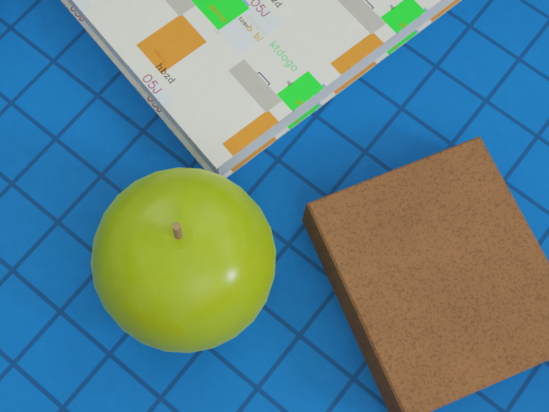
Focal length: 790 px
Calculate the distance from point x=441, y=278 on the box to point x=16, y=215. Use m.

0.161

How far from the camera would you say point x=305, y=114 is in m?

0.32

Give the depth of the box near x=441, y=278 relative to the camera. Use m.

0.279

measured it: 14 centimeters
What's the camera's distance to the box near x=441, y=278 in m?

0.14

